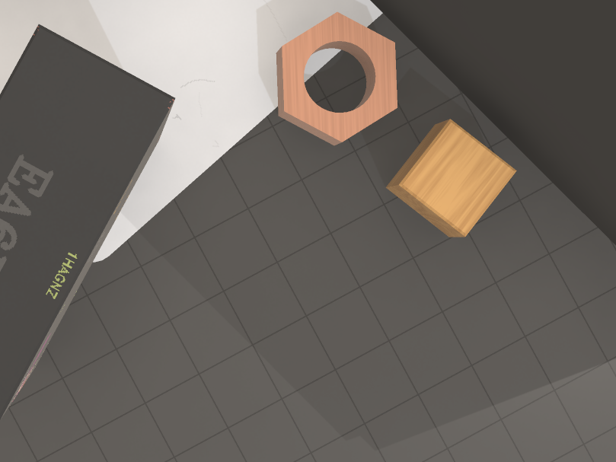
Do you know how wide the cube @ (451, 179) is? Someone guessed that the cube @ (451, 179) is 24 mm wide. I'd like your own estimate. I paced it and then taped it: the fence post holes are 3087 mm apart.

Maybe 31 mm.

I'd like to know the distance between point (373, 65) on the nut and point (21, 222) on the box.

Straight line: 193 mm.

